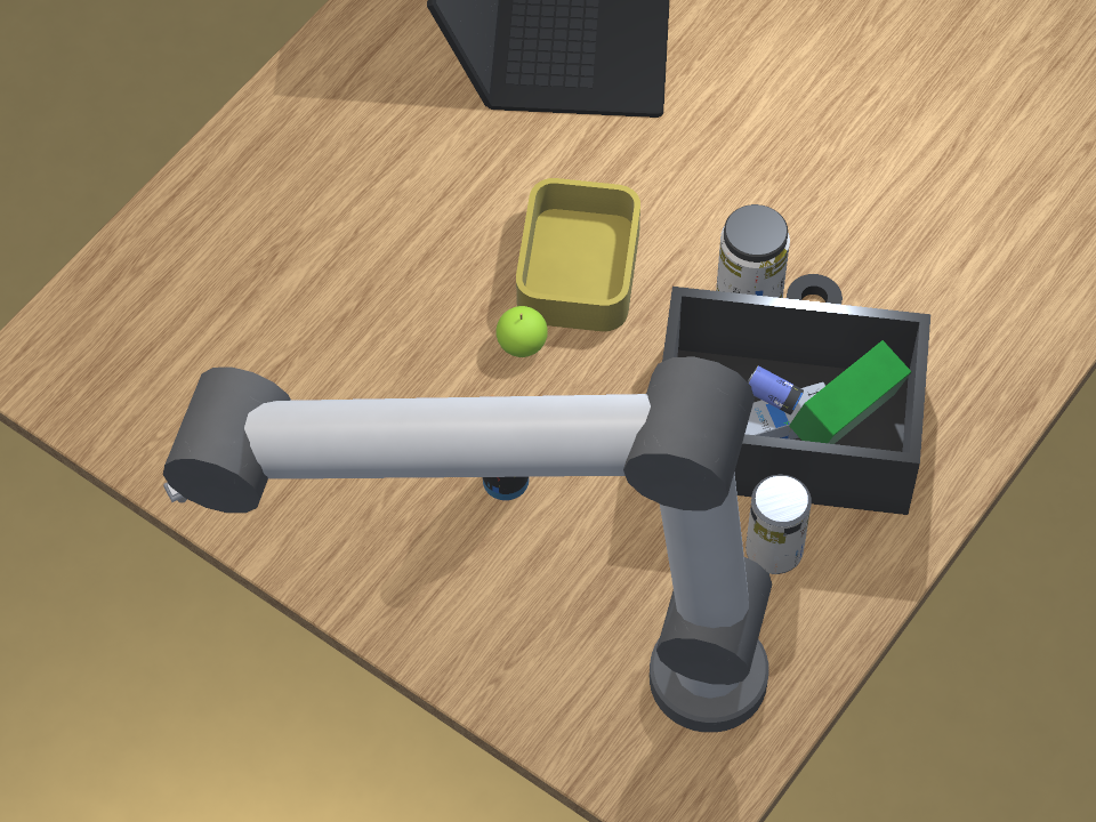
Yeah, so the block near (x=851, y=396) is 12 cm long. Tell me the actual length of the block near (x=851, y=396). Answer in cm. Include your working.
Actual size ≈ 12.0 cm, as given
So the length is 12.0 cm.
